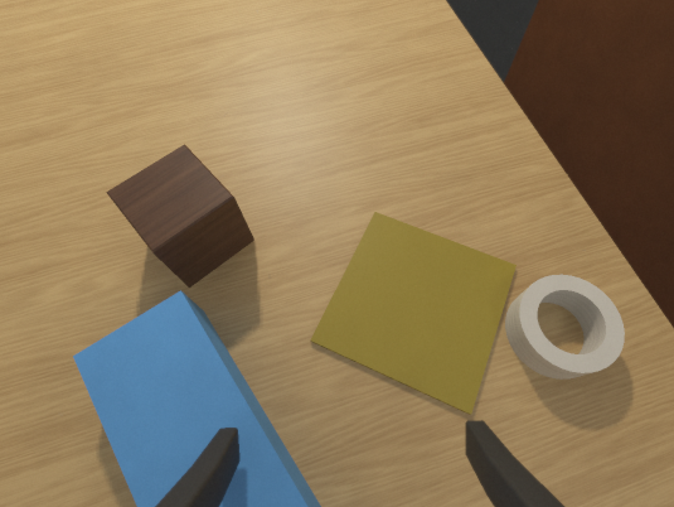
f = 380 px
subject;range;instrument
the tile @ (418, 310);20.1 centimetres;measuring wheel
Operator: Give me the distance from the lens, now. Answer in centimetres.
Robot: 20.1
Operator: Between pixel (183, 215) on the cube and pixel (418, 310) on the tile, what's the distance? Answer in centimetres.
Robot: 12.7
